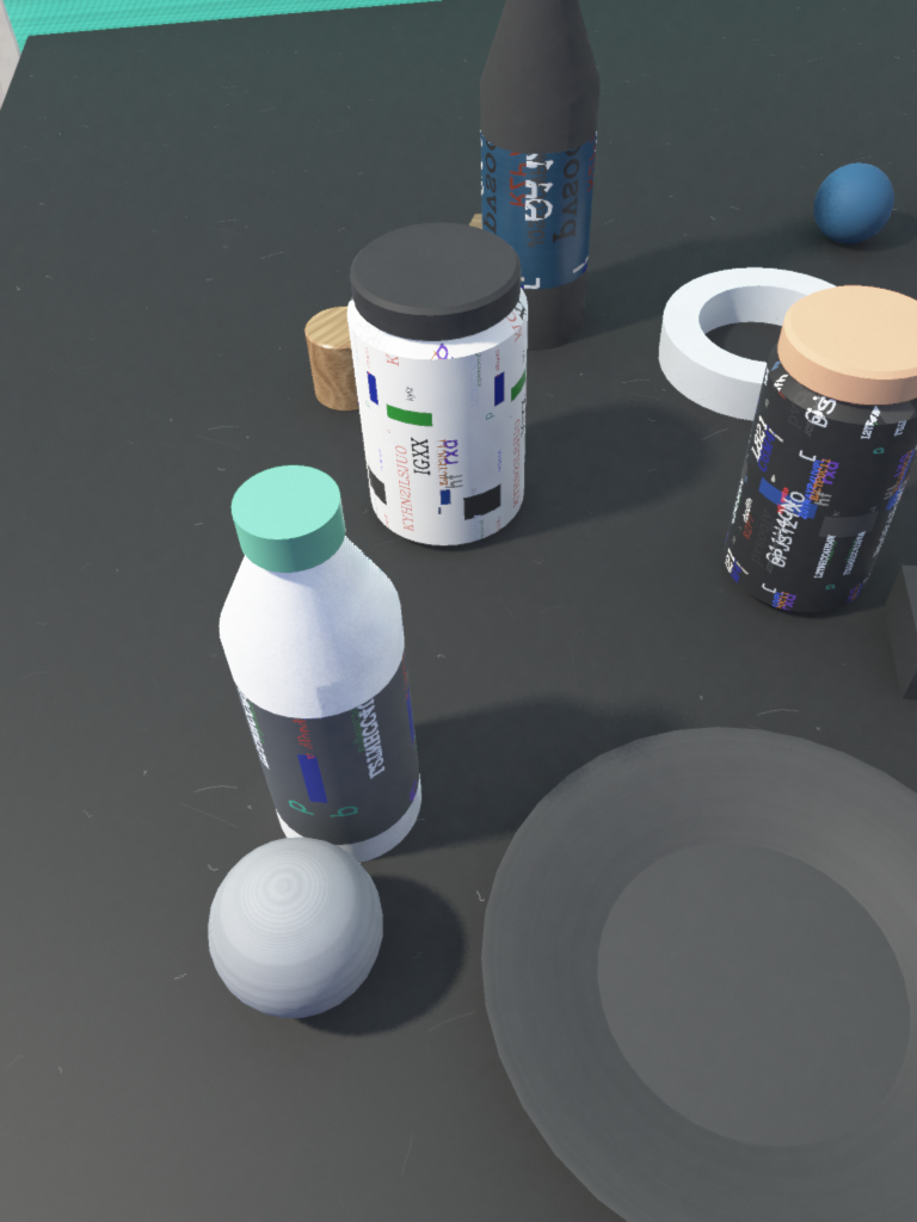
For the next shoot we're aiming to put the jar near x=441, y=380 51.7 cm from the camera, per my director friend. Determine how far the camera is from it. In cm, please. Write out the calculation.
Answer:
Actual span ≈ 14.1 cm
Endpoints: (437, 223), (437, 544)
Span in pixels = 544 - 223 = 321 px
Focal length ≈ 1020 px
Distance from the camera = focal length * actual span / span in pixels = 1020 * 14.1 / 321 = 44.8 cm
